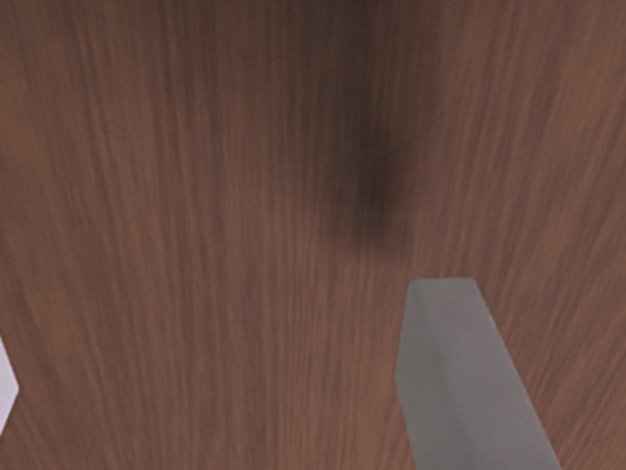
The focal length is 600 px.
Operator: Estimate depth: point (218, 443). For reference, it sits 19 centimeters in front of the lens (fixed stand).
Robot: 19 centimeters
